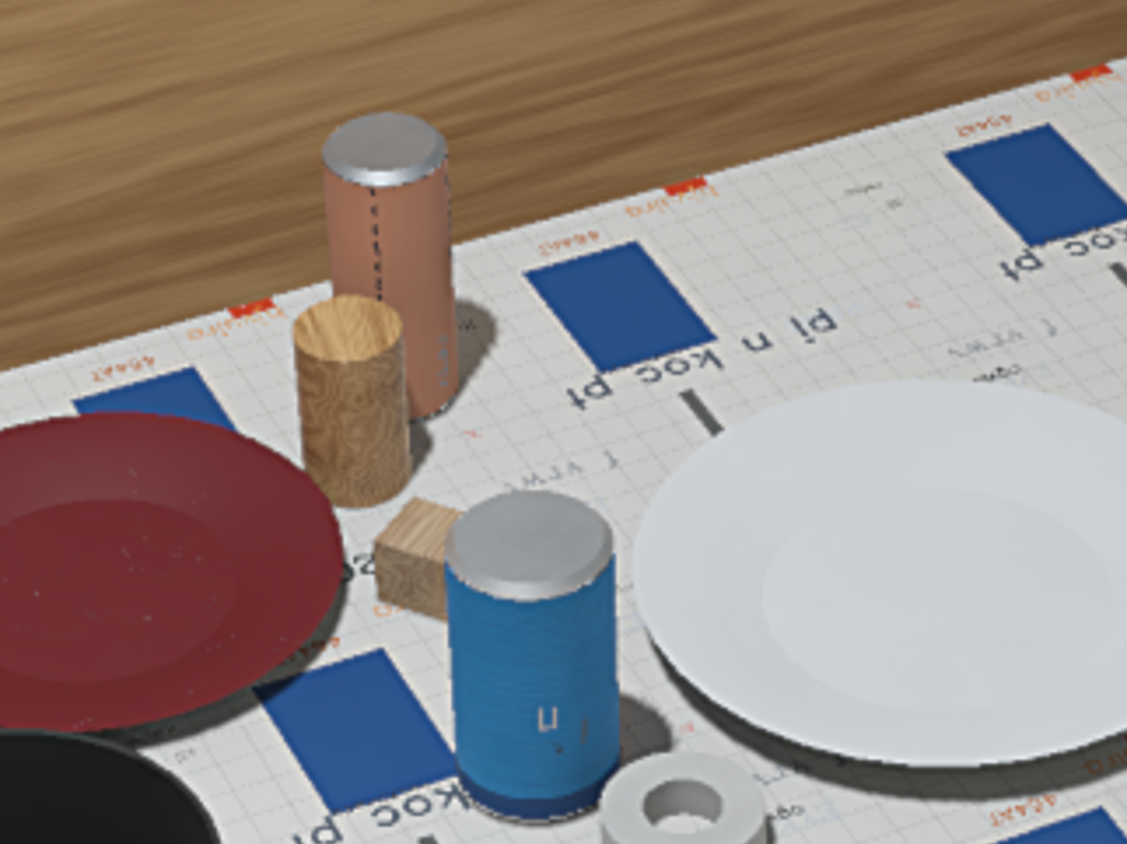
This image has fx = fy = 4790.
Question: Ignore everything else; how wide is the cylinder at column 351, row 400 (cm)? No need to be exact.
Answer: Somewhere near 5 cm.

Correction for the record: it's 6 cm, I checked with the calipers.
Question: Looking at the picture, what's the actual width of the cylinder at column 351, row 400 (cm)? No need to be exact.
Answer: 6 cm

